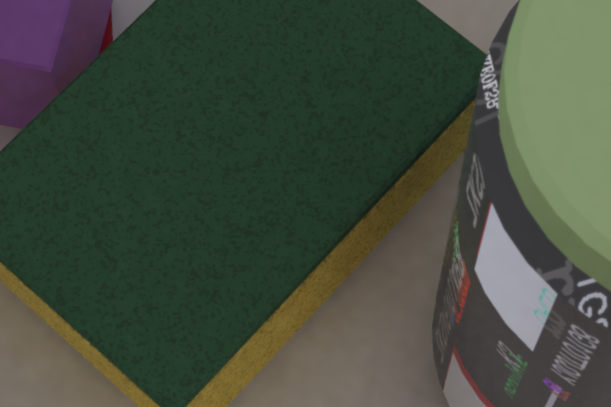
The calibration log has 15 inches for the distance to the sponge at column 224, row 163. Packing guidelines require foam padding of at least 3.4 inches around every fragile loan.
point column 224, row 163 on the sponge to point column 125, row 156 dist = 1 inch
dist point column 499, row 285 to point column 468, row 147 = 1 inch
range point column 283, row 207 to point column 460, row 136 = 2 inches
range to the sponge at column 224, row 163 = 15 inches
